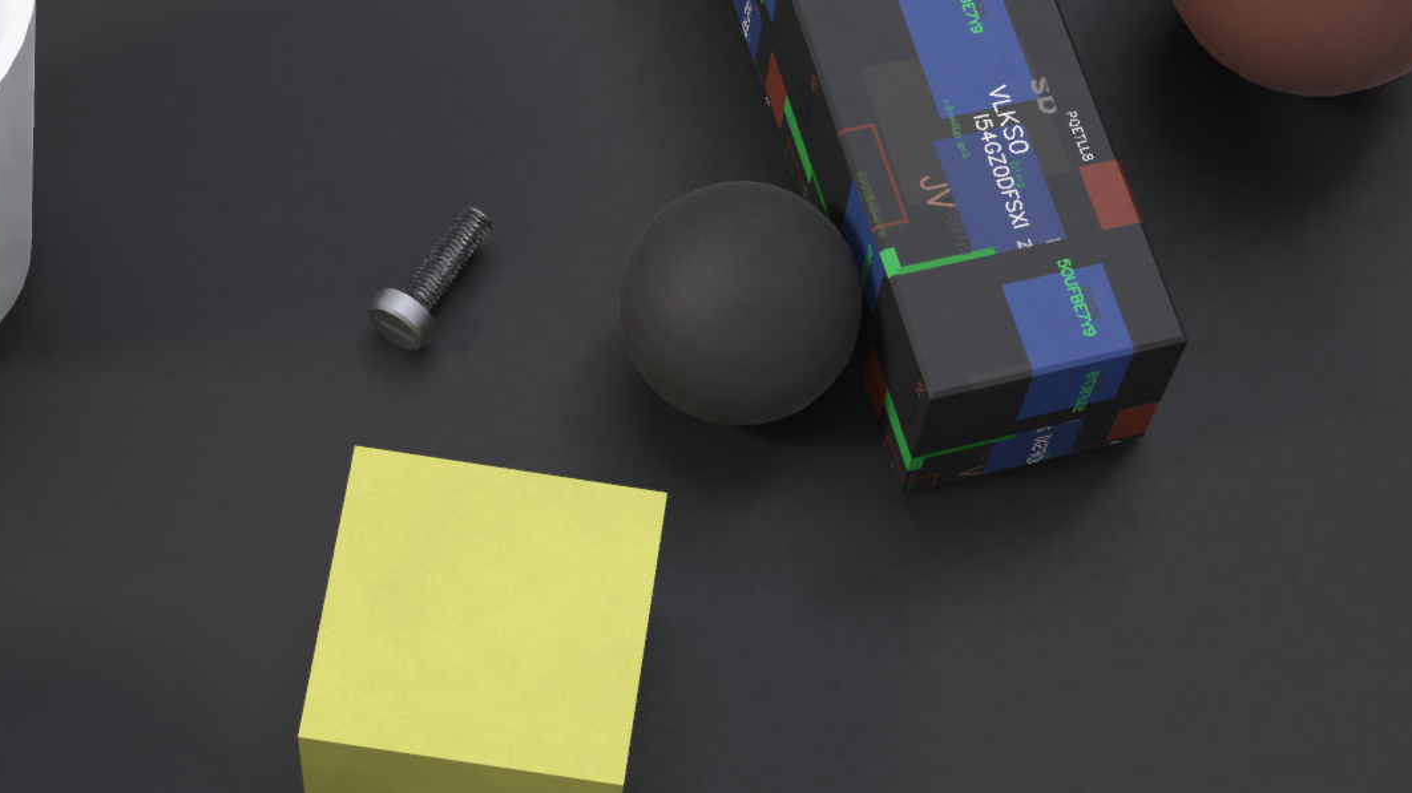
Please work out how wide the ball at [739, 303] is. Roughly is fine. 0.04 m
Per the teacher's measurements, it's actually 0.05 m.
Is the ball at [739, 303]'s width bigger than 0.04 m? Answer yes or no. yes
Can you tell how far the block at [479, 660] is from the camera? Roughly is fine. 0.6 m
